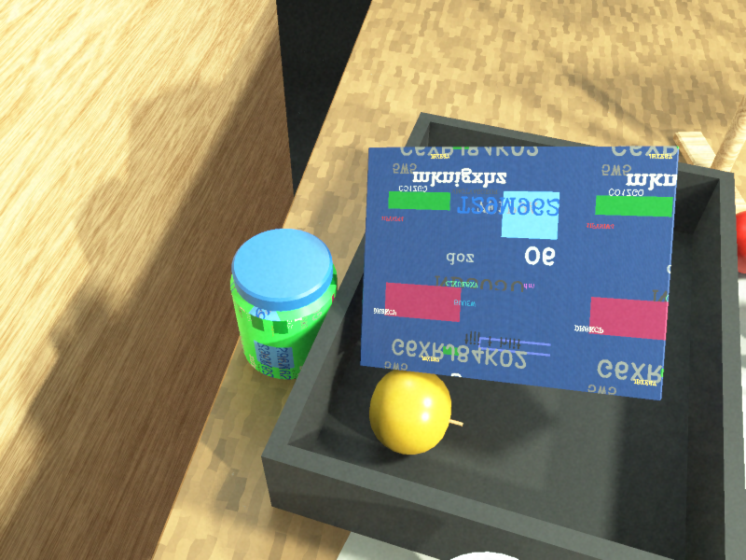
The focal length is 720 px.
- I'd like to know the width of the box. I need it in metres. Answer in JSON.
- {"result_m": 0.206}
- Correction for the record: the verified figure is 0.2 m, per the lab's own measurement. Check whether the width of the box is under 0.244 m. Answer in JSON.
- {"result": true}
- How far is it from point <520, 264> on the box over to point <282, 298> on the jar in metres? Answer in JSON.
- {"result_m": 0.166}
